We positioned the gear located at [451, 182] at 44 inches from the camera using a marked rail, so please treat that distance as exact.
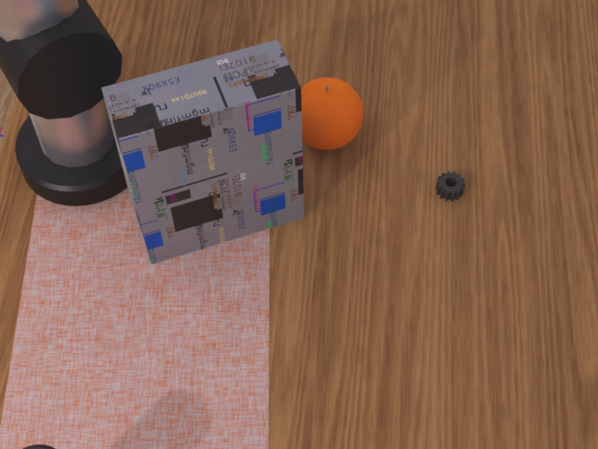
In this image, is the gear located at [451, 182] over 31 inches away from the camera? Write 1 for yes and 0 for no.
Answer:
1
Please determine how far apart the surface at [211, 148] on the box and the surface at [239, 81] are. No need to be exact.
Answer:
Approx. 3 inches.
